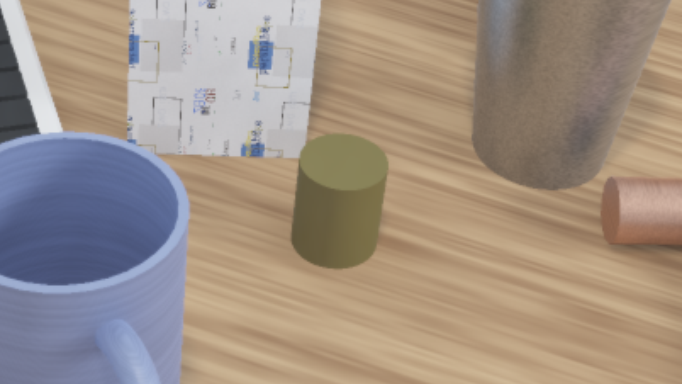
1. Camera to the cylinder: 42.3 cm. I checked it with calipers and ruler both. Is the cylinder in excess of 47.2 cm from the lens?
no
